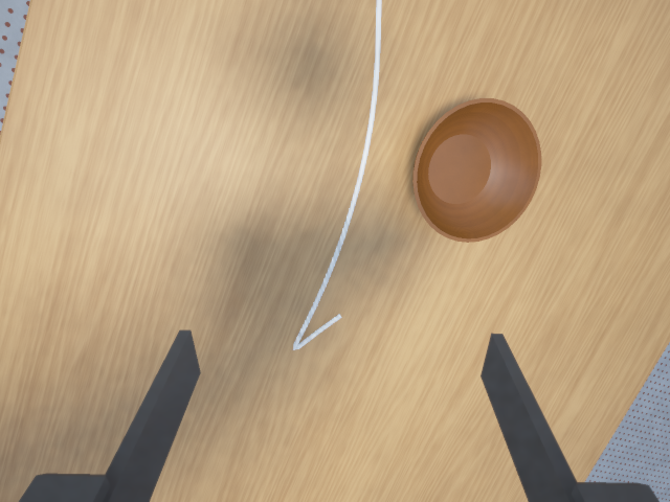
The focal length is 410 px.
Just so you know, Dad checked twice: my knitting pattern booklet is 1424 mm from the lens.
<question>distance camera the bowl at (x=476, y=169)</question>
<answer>Around 348 mm</answer>
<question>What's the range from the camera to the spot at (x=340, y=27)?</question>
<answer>Around 294 mm</answer>
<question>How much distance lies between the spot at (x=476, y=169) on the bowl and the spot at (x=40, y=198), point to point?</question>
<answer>Around 332 mm</answer>
